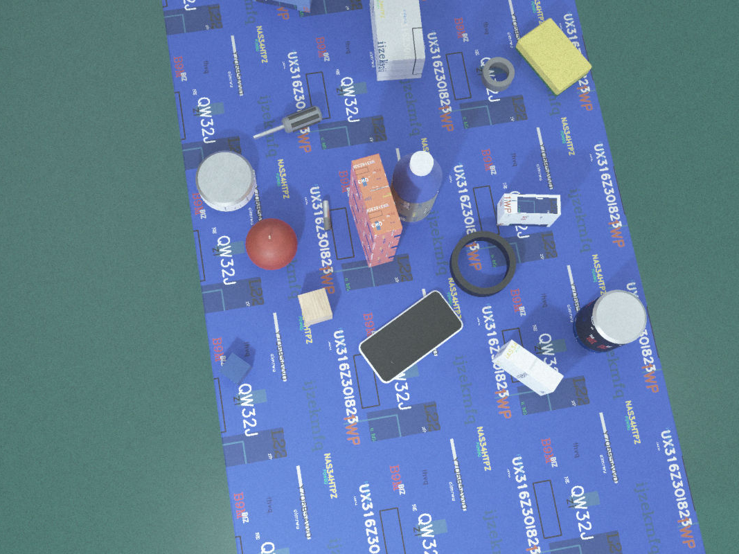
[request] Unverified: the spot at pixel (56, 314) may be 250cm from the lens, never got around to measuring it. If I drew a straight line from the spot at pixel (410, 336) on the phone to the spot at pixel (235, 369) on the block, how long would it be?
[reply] about 25cm
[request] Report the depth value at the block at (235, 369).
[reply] about 124cm
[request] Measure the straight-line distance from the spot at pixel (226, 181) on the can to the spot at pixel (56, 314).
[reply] about 107cm
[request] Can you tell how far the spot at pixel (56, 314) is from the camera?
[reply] about 217cm
